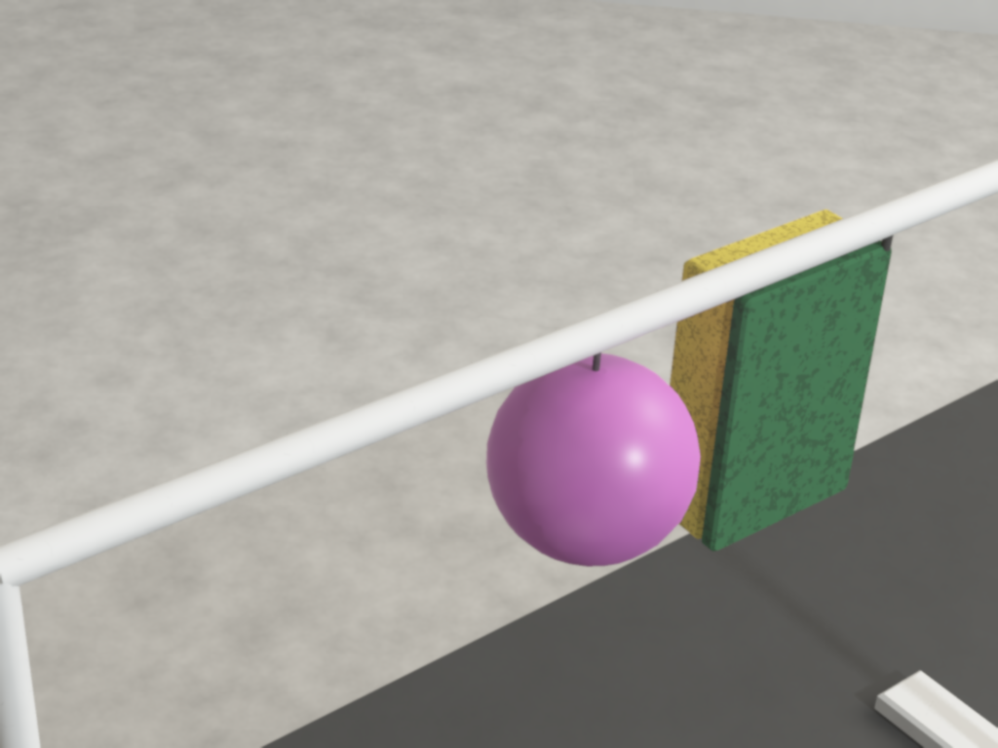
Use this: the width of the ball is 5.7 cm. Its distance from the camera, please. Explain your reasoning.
Real span ~ 5.7 cm (given)
Endpoints: (496, 504), (693, 424)
Apparent span = sqrt((693 - 496)**2 + (504 - 424)**2) = 213 px
Focal length ~ 1820 px
Distance = focal length * real span / apparent span = 1820 * 5.7 / 213 = 48.7 cm
